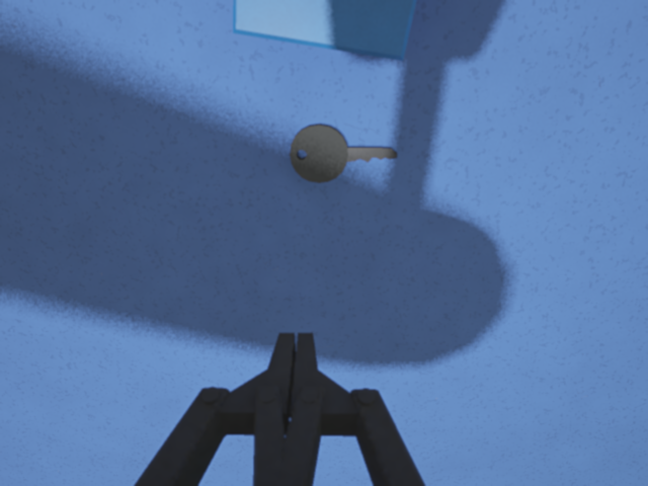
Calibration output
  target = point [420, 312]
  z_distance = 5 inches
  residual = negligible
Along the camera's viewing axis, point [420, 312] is 5 inches out.
